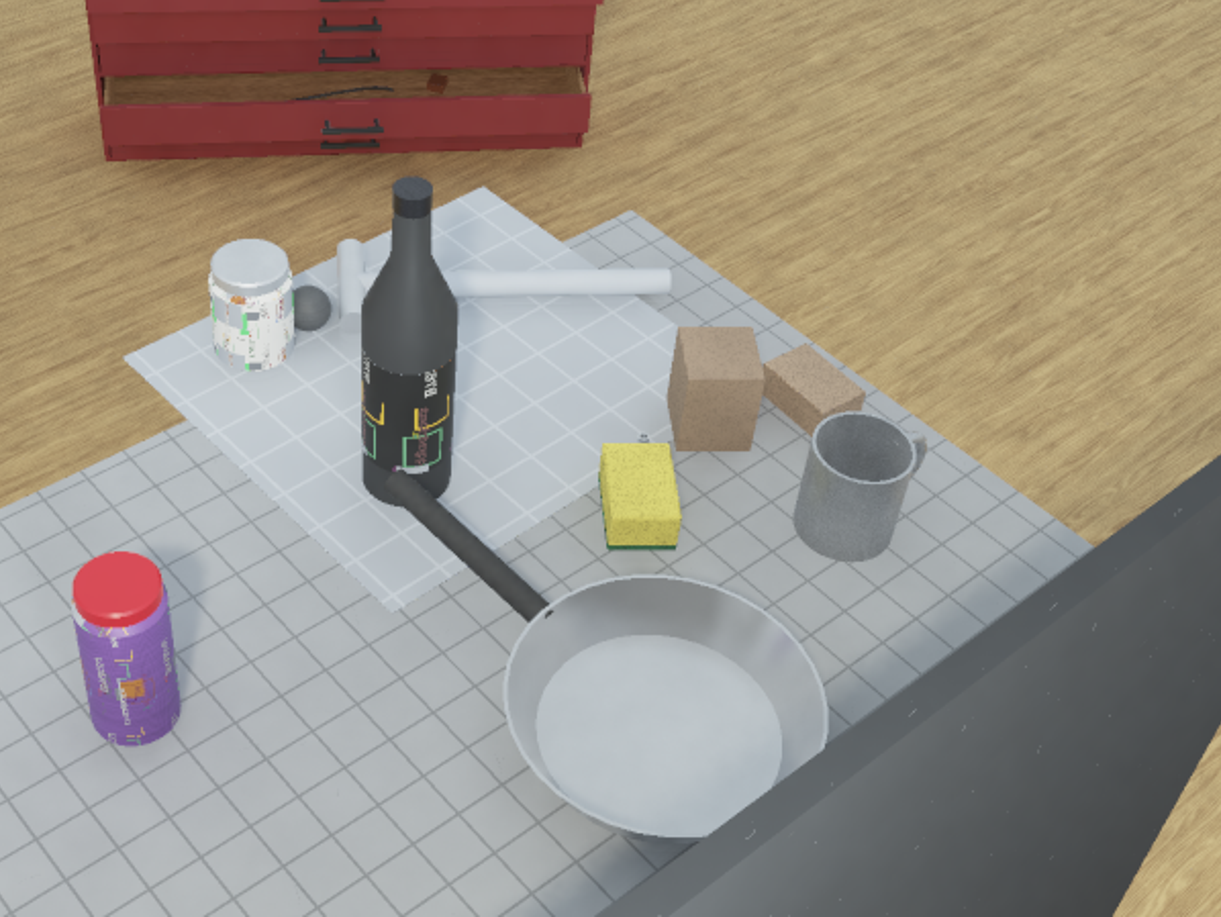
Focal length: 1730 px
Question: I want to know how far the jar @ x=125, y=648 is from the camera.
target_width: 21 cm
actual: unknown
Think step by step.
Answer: True size ~ 6.2 cm
Opposite edges: (81, 654), (172, 642)
Apparent size = sqrt((172 - 81)**2 + (654 - 642)**2) = 92 px
Distance = focal length * true size / apparent size = 1730 * 6.2 / 92 = 116.6 cm
